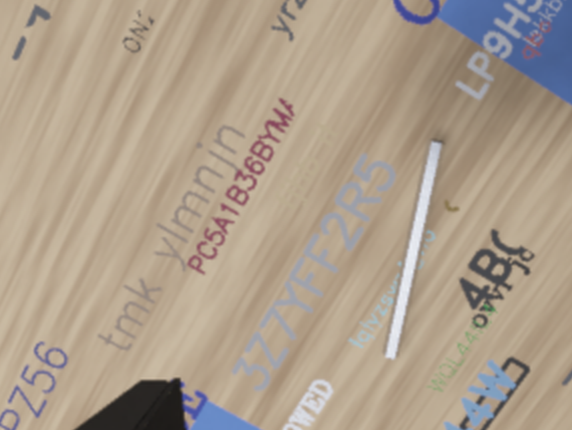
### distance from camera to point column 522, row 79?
About 165 mm.

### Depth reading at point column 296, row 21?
175 mm, roughly.

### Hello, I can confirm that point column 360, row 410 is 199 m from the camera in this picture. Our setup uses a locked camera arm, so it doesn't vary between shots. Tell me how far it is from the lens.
199 m can't be right. It looks like about 199 mm.

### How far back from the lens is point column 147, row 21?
I'd say 184 mm.

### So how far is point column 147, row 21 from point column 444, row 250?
The distance is about 102 mm.

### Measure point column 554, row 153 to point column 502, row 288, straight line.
Approximately 42 mm.

